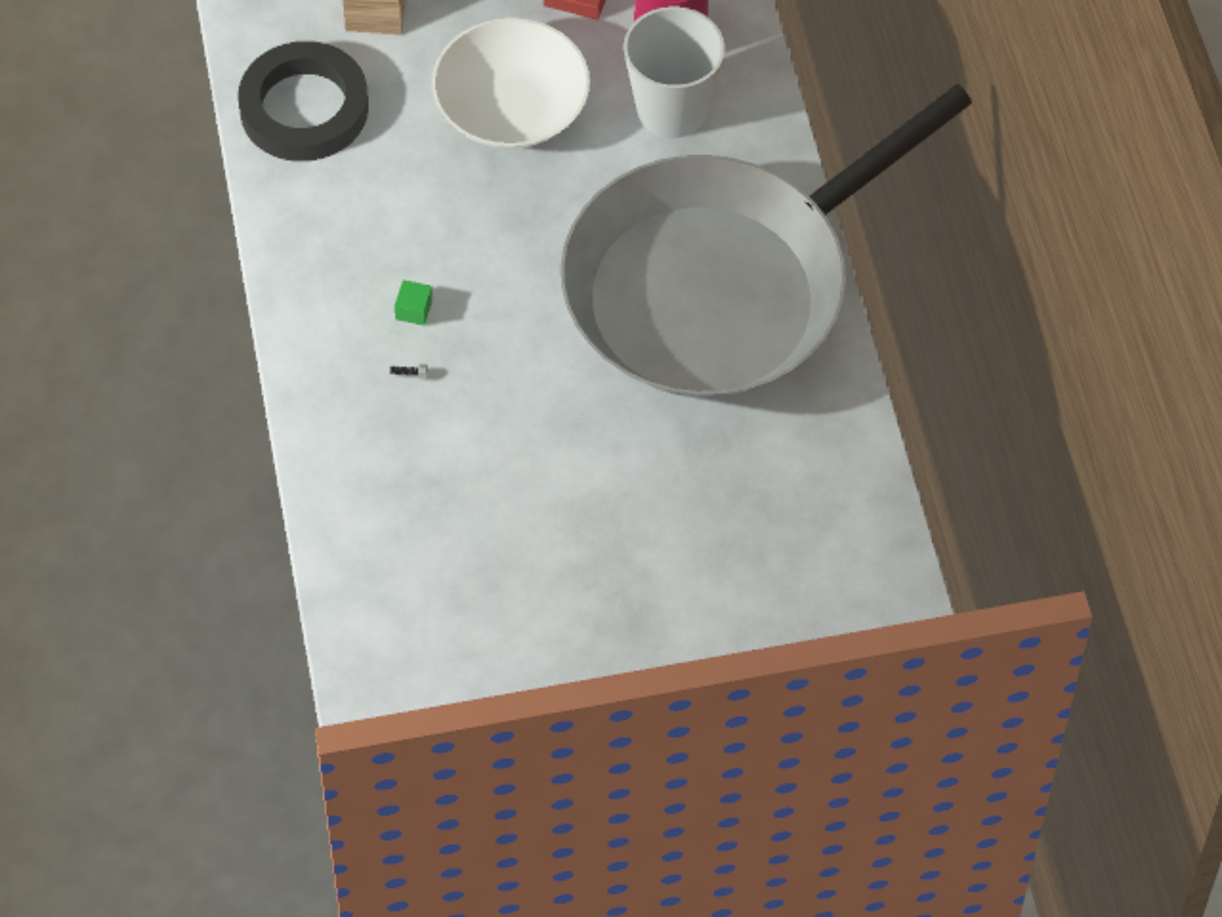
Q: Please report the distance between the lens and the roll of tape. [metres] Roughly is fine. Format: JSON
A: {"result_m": 3.1}
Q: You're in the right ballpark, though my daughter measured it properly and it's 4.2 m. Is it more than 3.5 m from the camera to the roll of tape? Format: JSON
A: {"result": true}
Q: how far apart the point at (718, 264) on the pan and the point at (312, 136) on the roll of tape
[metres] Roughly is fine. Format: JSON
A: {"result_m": 0.5}
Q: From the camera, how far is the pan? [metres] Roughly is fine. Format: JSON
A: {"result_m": 4.1}
